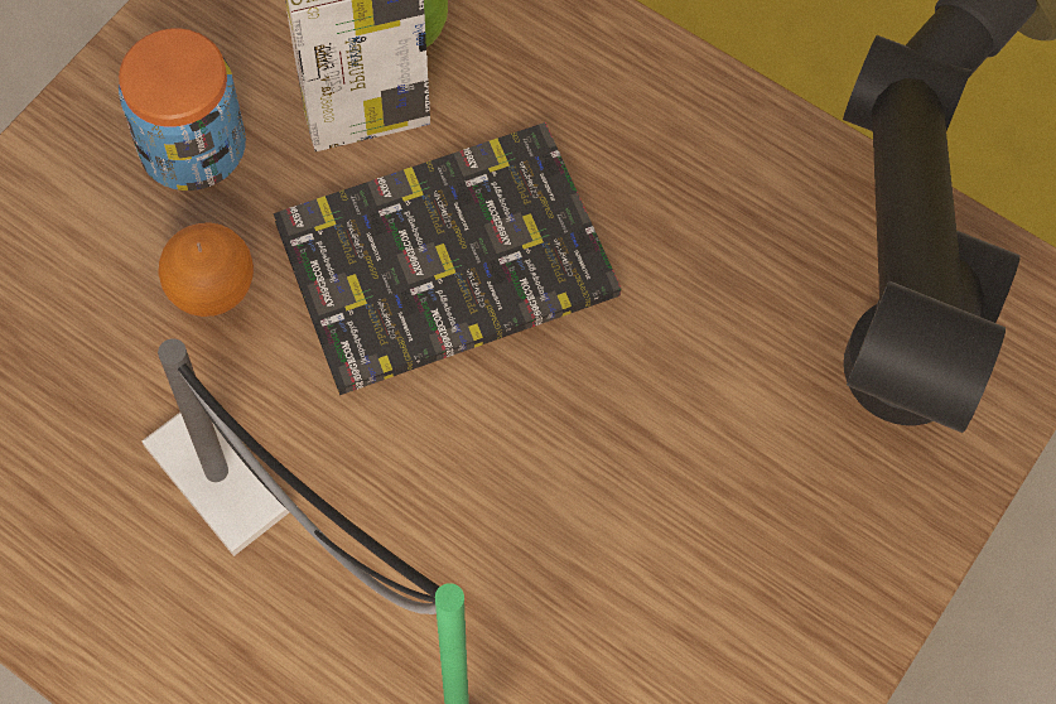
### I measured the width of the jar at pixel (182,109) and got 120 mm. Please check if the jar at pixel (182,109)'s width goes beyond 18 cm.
no

